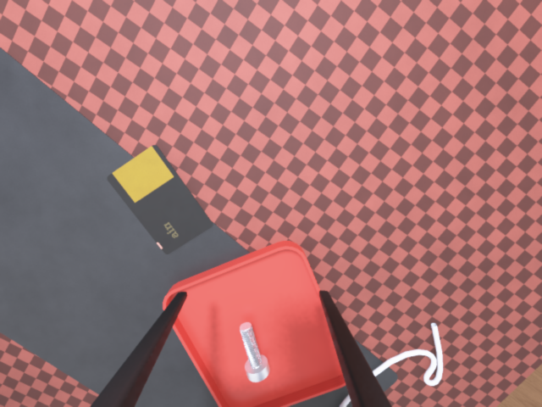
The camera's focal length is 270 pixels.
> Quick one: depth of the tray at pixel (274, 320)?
about 26.6 centimeters
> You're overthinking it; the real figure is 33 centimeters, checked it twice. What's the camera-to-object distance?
33 centimeters
